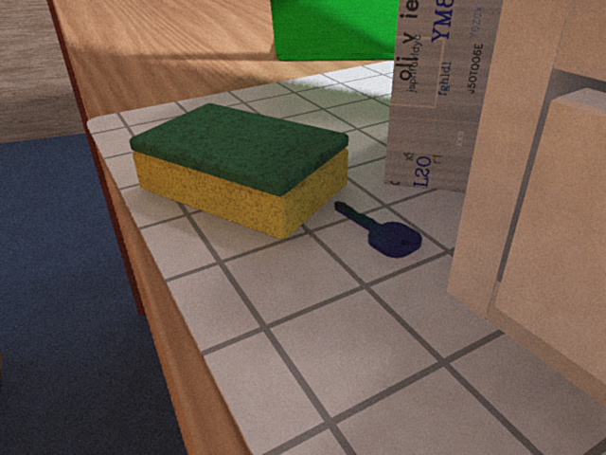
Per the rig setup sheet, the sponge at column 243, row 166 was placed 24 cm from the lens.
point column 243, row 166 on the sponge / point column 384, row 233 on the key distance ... 8 cm
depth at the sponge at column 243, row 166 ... 24 cm
